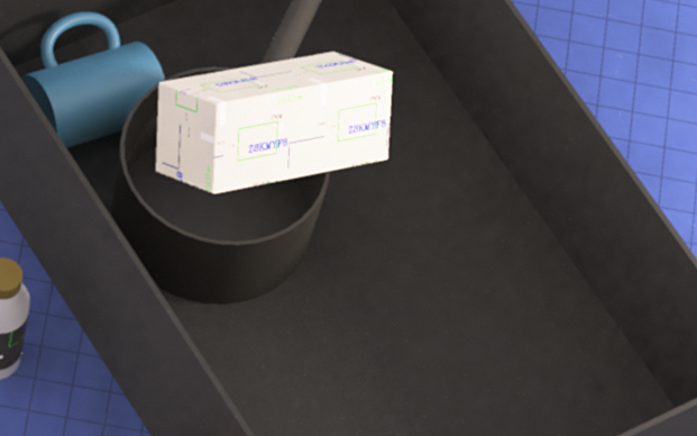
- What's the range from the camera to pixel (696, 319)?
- approximately 343 cm
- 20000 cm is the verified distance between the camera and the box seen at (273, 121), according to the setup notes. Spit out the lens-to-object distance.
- I think there's been a mix-up: it looks like 336 cm, not 20000 cm.
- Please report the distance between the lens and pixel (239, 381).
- approximately 347 cm
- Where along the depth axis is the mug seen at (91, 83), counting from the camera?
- approximately 352 cm
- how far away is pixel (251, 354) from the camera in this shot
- approximately 349 cm
